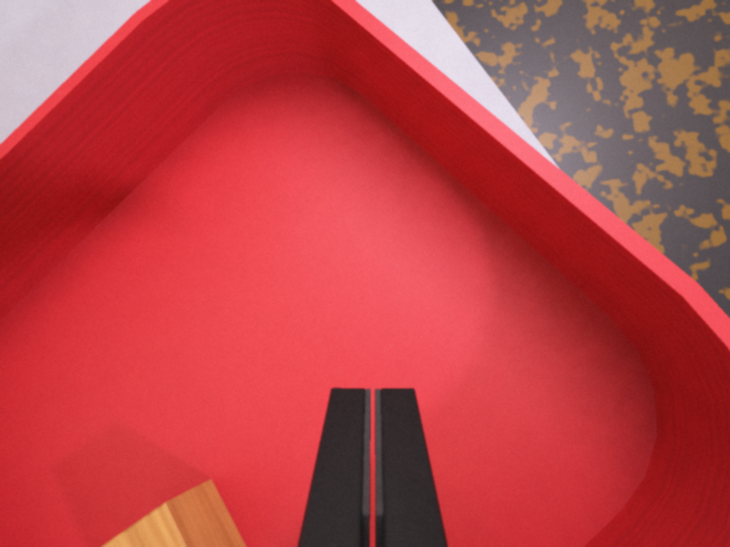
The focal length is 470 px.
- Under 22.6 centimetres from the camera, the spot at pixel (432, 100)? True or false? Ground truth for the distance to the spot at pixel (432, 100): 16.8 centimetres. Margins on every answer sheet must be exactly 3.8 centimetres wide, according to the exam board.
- true
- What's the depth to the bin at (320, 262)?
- roughly 22.2 centimetres
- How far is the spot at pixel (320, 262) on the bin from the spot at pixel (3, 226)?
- roughly 14.2 centimetres
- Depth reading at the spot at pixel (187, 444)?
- roughly 21.8 centimetres
